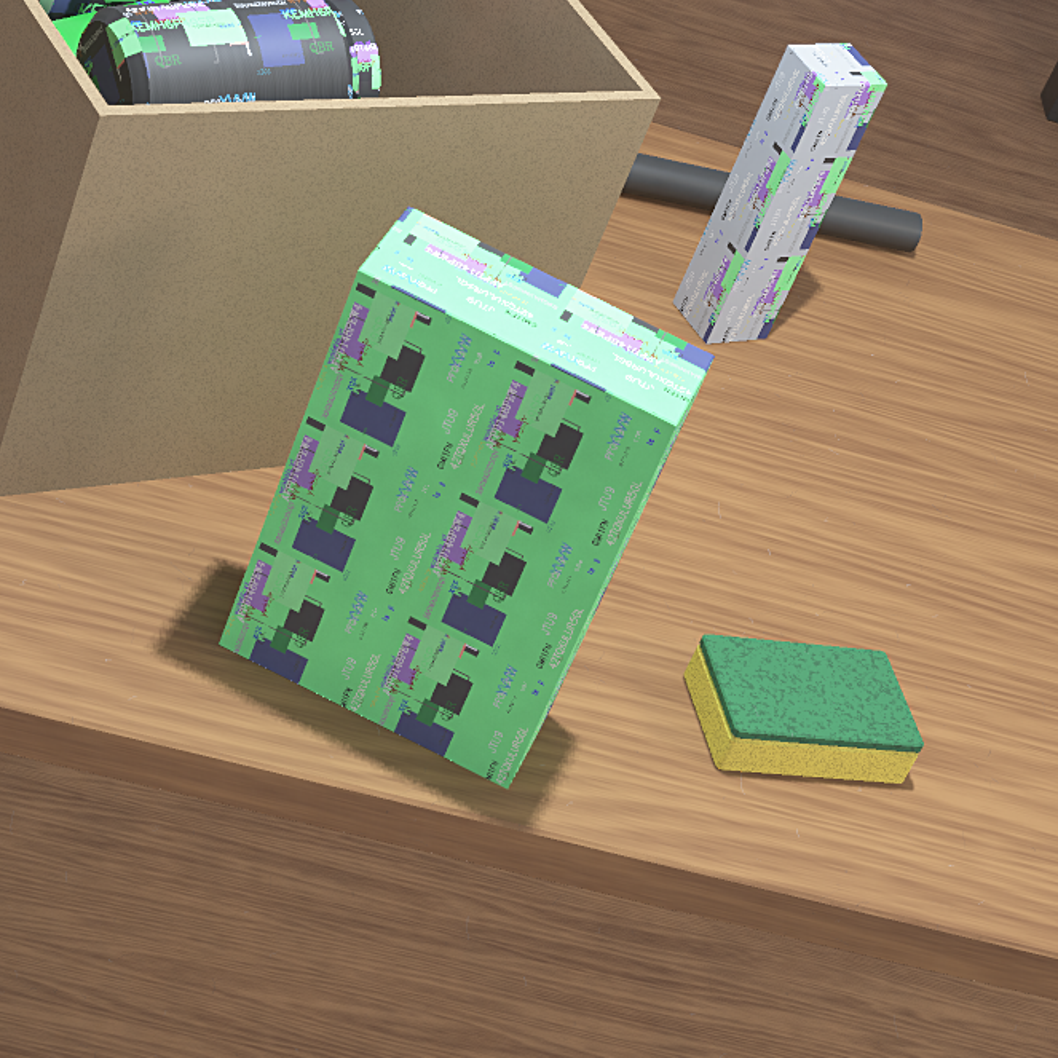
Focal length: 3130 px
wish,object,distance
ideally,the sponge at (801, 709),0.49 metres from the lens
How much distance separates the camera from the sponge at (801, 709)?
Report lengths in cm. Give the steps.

True size ≈ 10.9 cm
Edges: (692, 699), (913, 719)
Size in the image = sqrt((913 - 692)^2 + (719 - 699)^2) = 222 px
Distance from the camera = focal length * true size / size in the image = 3130 * 10.9 / 222 = 153.7 cm
